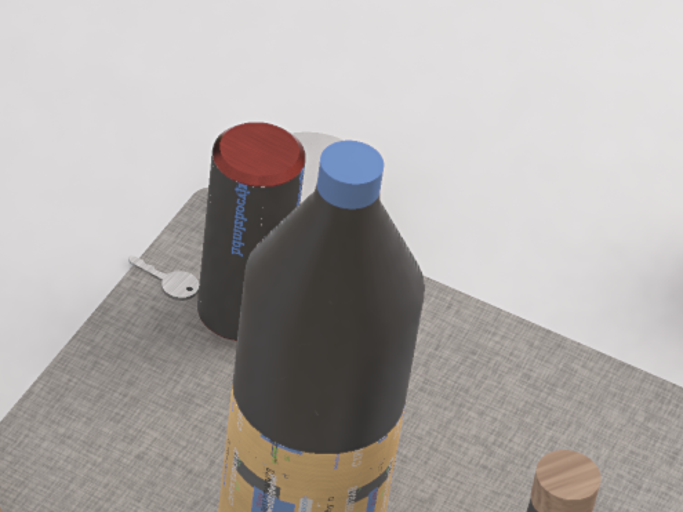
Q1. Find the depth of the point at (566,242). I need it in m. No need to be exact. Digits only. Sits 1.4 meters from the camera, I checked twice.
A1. 1.4

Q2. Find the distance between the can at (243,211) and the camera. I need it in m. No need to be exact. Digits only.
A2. 1.3

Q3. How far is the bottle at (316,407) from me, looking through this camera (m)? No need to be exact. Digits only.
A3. 1.1

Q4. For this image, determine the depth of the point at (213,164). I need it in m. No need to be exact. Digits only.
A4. 1.3

